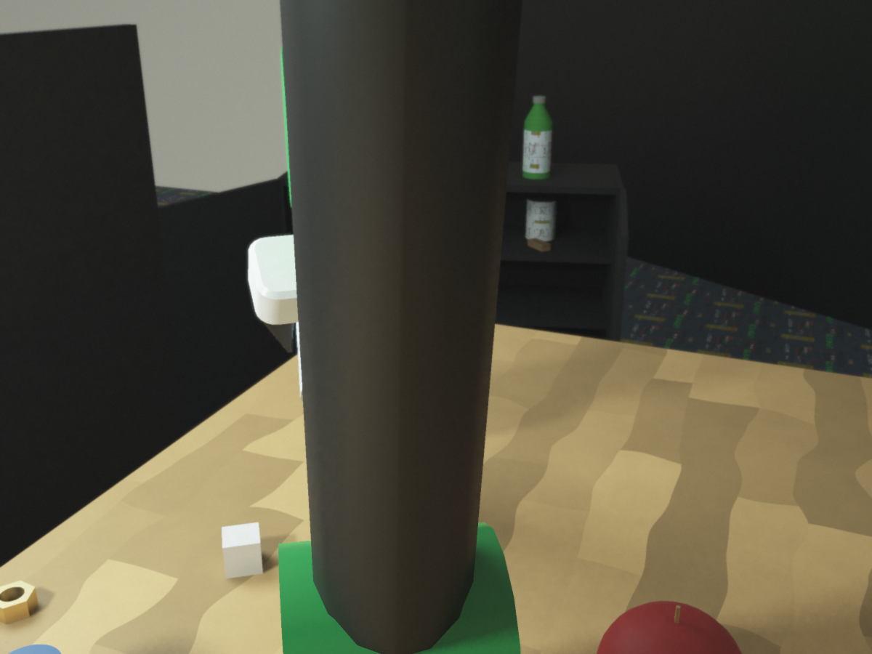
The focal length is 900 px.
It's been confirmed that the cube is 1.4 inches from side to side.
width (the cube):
1.4 inches
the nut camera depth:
32.7 inches
